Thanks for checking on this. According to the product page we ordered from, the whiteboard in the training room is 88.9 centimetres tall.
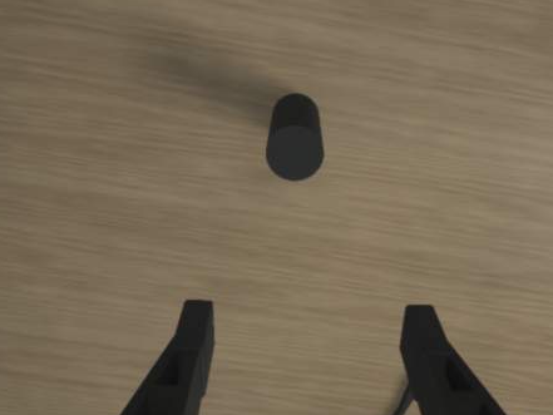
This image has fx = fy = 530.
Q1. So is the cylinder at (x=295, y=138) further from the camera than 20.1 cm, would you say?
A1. Yes

